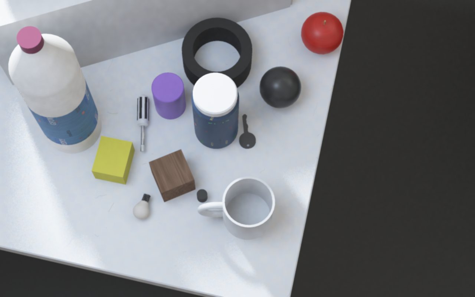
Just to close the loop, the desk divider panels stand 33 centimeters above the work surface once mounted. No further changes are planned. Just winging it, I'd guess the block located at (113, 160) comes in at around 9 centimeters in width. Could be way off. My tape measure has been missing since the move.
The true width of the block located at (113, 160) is 5 centimeters.
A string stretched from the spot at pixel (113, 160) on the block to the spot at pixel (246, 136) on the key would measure 21 centimeters.
